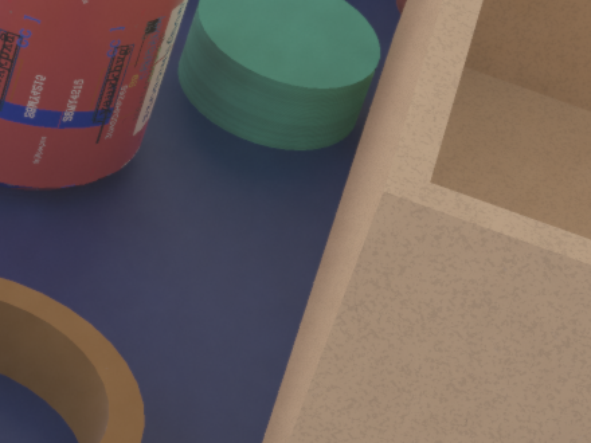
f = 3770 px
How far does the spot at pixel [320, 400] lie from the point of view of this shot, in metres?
0.806 m
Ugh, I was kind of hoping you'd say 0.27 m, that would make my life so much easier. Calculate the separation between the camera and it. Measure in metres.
0.806 m
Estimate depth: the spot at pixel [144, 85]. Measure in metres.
1.097 m
